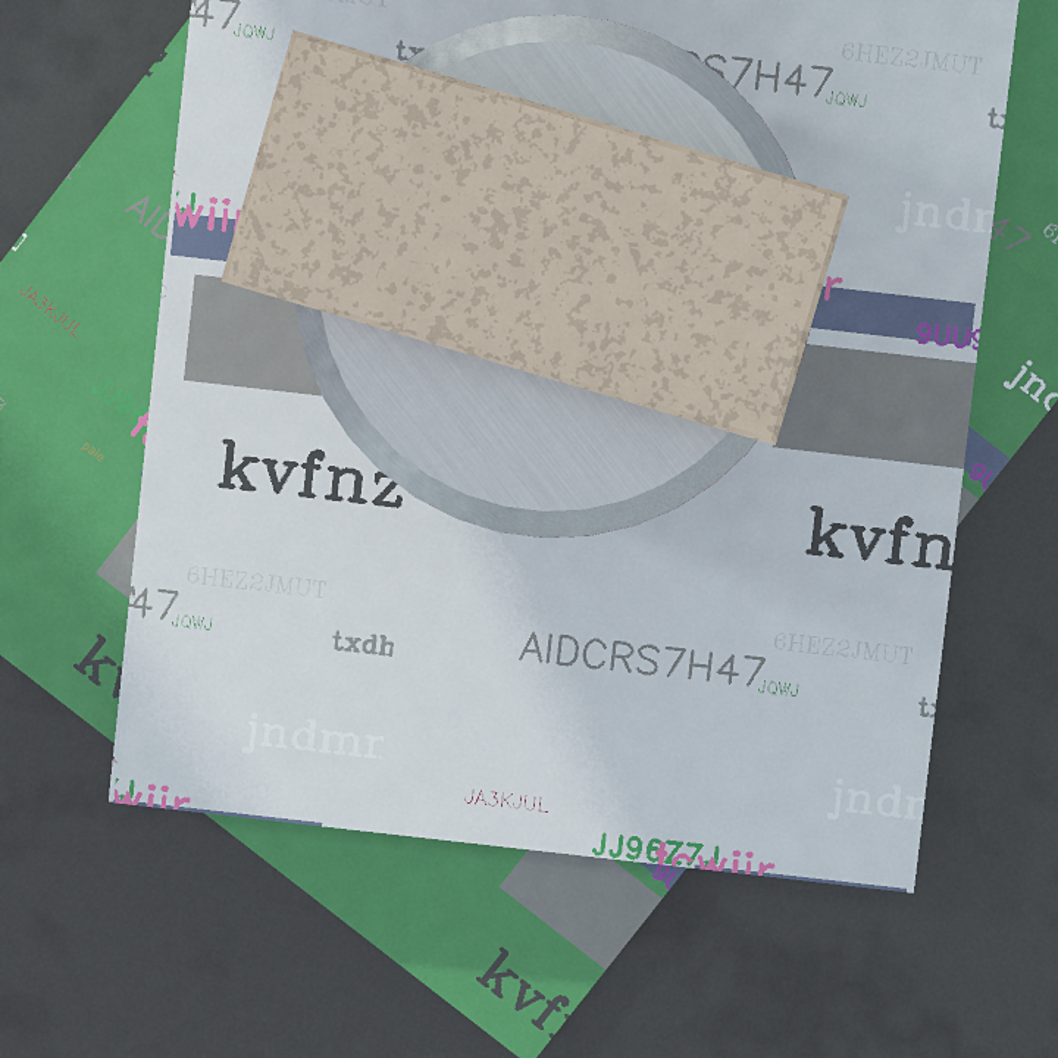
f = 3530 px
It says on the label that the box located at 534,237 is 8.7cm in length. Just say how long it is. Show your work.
Physical size ≈ 8.7 cm (as stated)
So the length is 8.7 cm.
